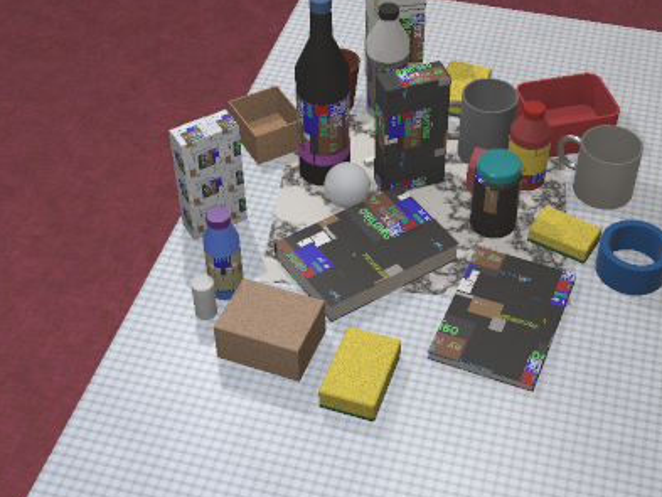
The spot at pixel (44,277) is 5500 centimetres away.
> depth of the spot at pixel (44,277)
I think there's been a mix-up: it looks like 271 centimetres, not 5500 centimetres.
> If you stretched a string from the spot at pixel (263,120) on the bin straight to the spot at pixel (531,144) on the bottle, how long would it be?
~43 centimetres
